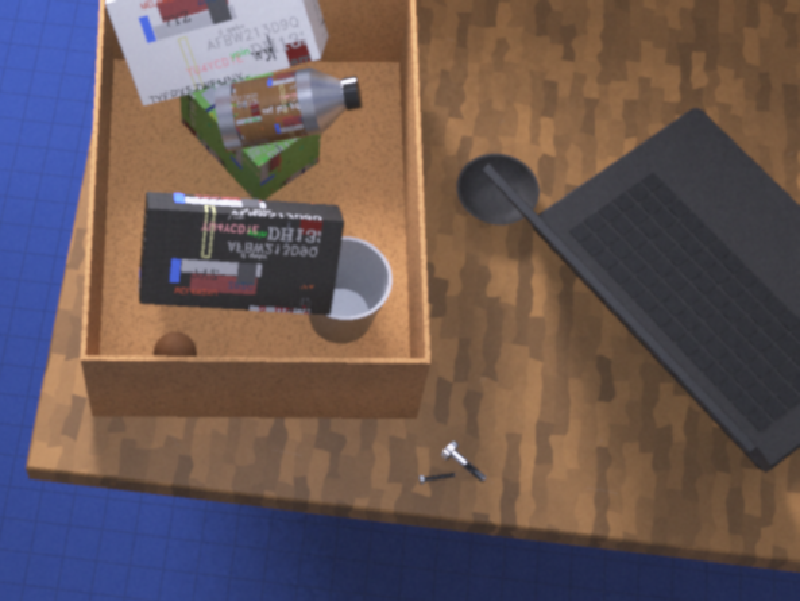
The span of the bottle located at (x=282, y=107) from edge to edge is 6cm.
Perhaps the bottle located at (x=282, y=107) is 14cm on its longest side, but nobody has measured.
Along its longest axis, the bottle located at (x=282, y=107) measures 13cm.
